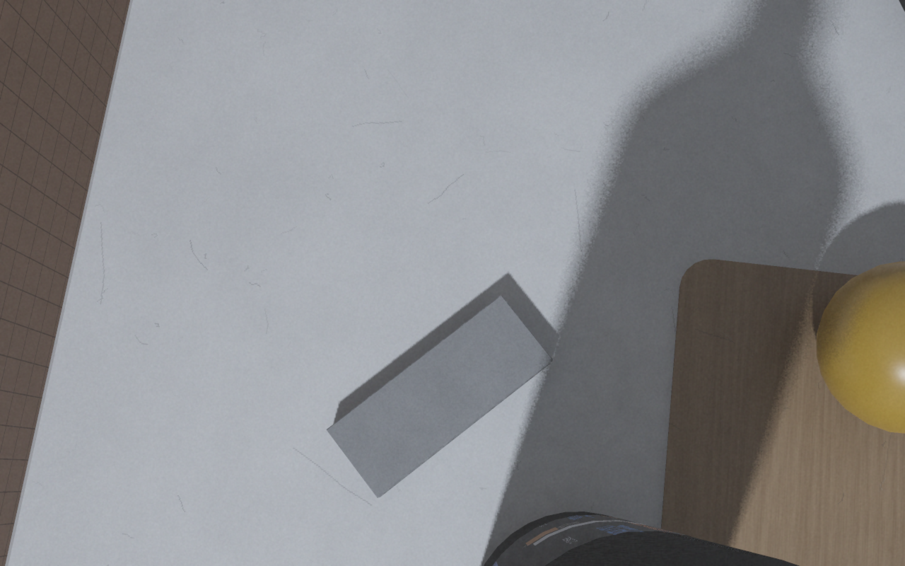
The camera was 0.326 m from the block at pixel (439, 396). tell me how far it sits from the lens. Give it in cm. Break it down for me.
Depth = 32.6 cm (as stated)
No estimate is needed, so the answer is 32.6 cm.
